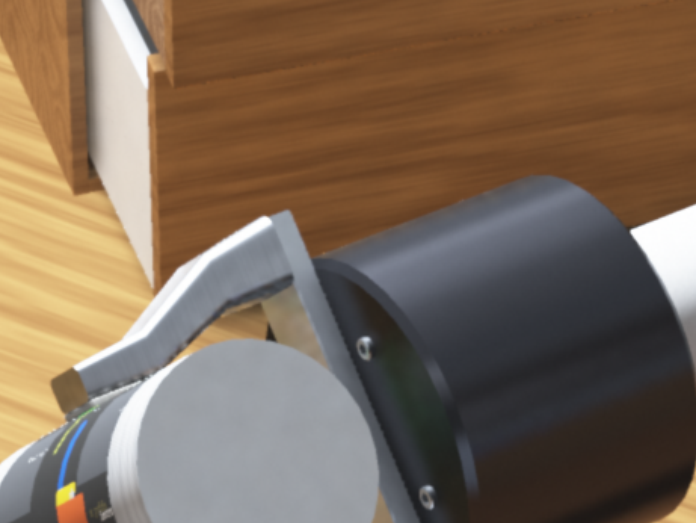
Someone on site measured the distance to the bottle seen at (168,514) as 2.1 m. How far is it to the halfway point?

1.05 m

